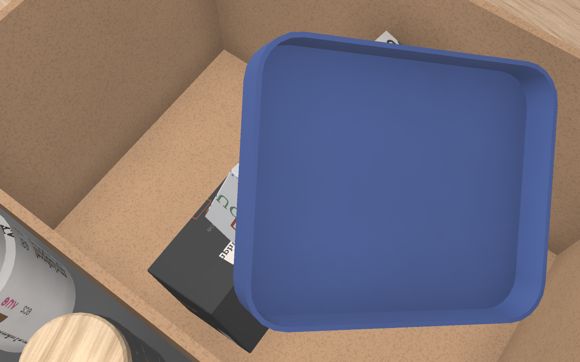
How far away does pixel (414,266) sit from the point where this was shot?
32.5 cm
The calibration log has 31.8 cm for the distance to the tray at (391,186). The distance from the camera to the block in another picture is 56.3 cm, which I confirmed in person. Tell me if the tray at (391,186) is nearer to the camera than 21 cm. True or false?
false
